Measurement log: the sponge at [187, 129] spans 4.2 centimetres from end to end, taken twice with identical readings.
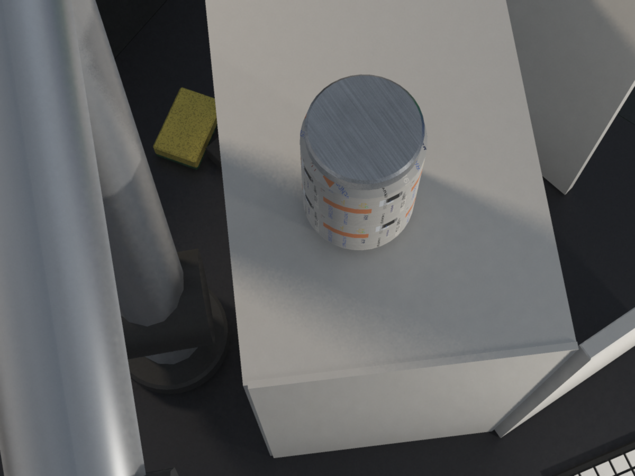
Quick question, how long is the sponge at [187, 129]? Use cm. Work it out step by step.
True span = 4.2 cm, as given
Answer: 4.2 cm
